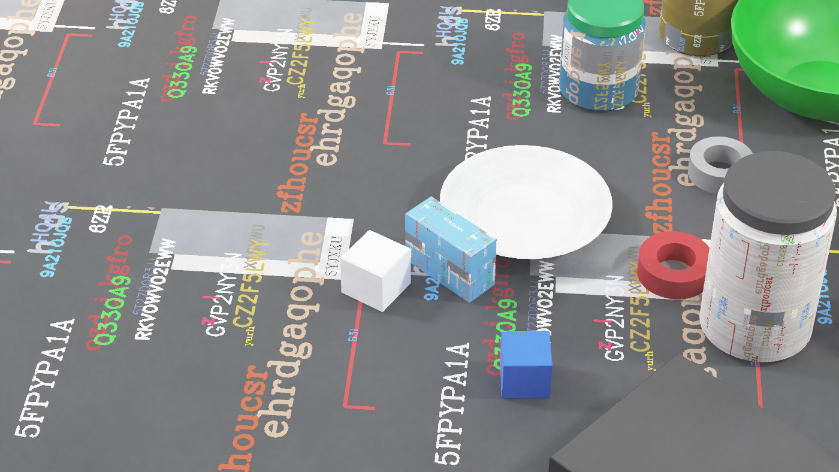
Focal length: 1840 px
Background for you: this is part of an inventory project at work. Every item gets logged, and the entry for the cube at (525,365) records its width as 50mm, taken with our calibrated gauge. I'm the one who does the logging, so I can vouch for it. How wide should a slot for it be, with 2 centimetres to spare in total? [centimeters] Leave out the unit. 7
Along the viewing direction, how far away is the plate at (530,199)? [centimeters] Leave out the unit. 200
